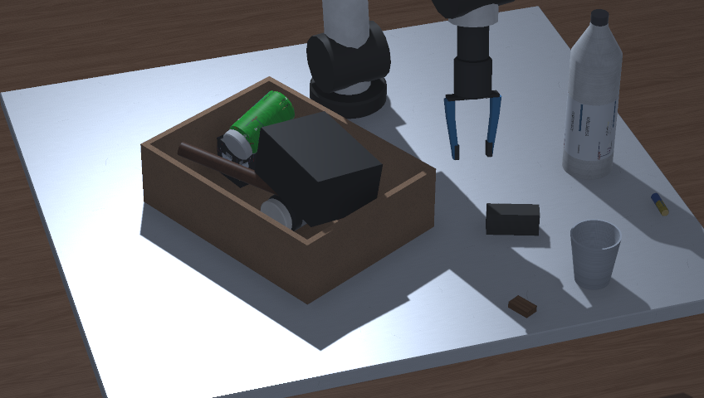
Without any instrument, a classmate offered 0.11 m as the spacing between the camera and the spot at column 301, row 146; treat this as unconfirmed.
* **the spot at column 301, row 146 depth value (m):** 3.68
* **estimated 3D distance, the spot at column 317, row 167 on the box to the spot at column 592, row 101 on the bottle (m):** 0.52
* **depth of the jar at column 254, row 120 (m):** 3.81
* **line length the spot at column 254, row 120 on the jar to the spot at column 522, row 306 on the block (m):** 0.57
